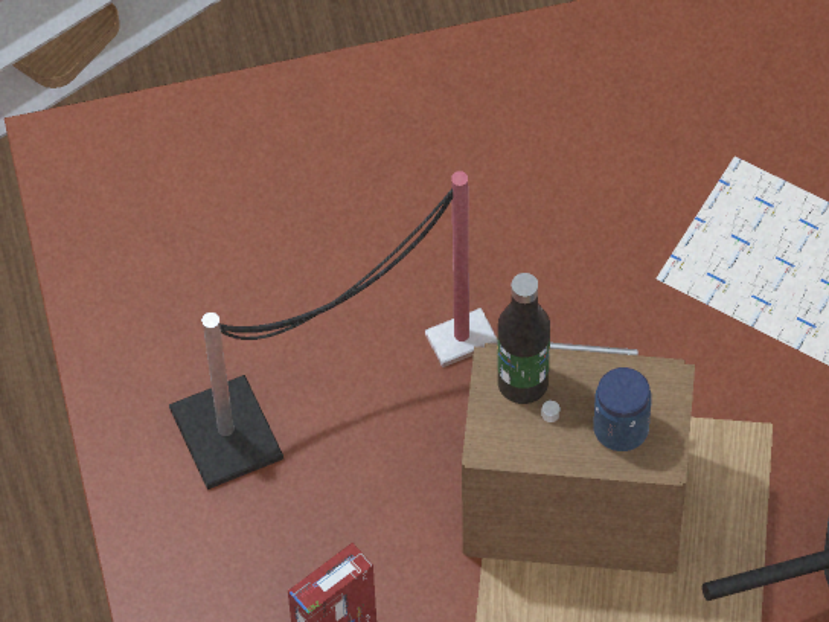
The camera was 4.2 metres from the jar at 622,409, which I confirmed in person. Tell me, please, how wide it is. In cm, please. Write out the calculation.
Distance = 420.0 cm (your figure)
Endpoints: (594, 407), (649, 410)
Size in pixels = sqrt((649 - 594)^2 + (410 - 407)^2) = 55 px
Focal length ≈ 3640 px
True size = distance * size in pixels / focal length = 420.0 * 55 / 3640 = 6.3 cm
